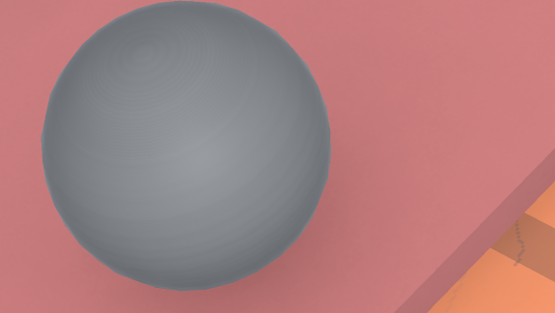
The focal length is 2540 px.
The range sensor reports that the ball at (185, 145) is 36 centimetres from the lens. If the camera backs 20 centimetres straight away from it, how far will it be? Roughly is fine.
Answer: 56 centimetres
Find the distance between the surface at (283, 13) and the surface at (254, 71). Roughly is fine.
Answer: 6 centimetres
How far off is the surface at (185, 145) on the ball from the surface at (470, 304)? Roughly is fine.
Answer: 5 centimetres
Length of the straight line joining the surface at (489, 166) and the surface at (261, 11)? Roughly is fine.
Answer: 5 centimetres
